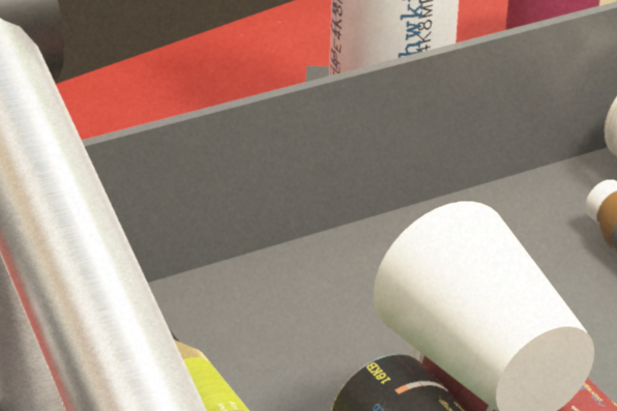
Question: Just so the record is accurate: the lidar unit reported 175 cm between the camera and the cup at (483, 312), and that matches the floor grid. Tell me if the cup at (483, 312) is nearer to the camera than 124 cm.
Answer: no

